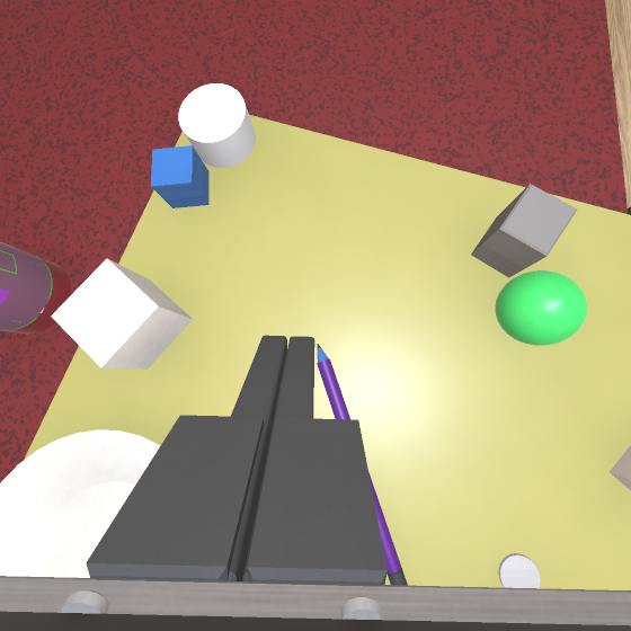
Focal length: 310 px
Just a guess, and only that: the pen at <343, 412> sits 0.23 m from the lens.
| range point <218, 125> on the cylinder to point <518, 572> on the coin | 0.326 m. |
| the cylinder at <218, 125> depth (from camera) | 0.211 m. |
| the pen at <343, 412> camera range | 0.187 m. |
